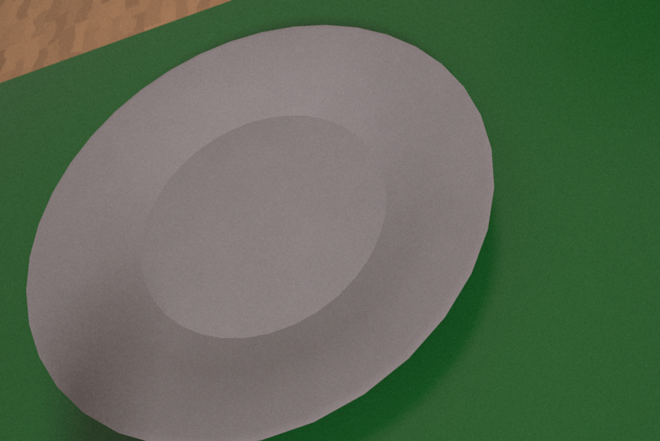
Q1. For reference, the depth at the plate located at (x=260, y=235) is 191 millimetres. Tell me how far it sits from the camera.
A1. 191 millimetres.

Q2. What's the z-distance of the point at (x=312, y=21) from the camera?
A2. Roughly 253 millimetres.

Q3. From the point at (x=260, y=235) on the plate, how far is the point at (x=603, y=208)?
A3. Roughly 109 millimetres.

